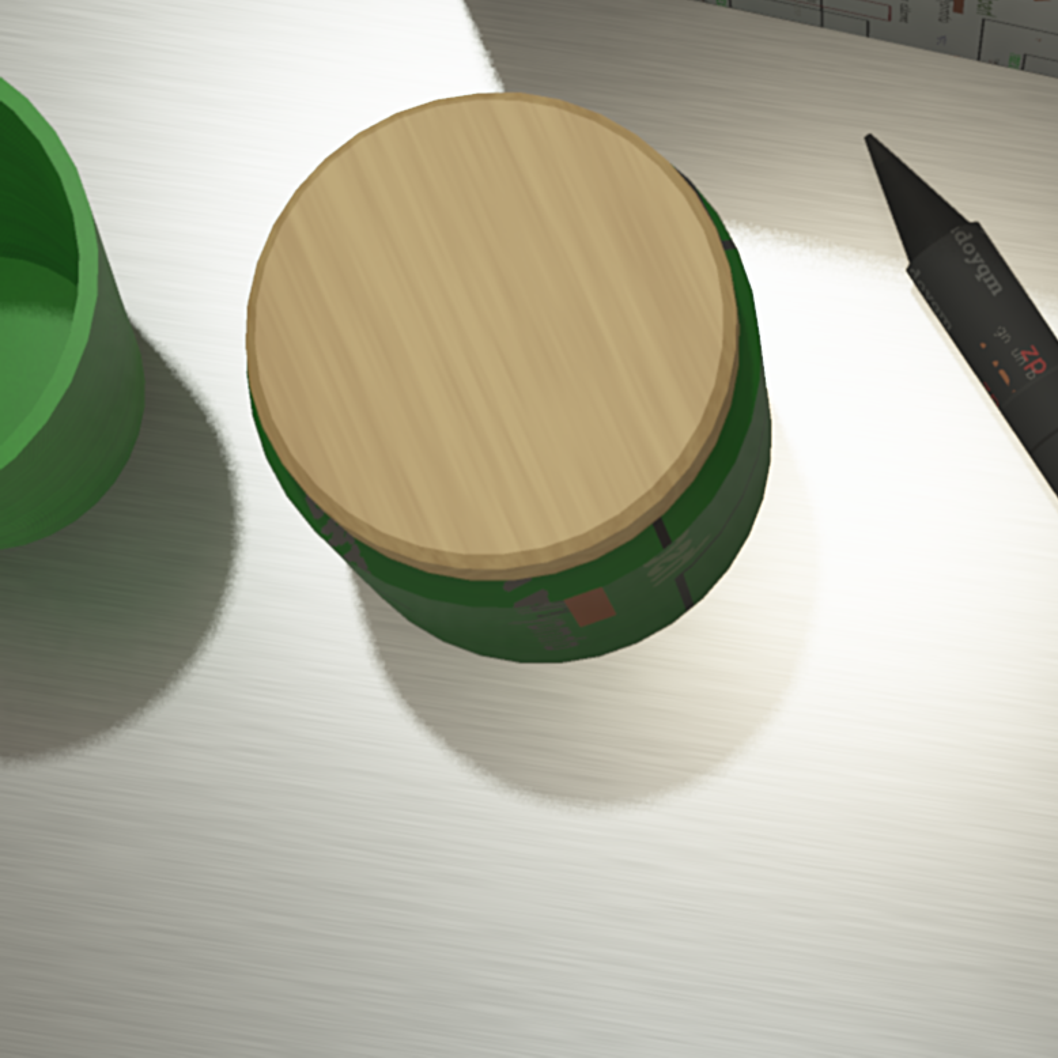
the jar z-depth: 0.47 metres
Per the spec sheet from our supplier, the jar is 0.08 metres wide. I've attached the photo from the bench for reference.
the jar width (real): 0.08 metres
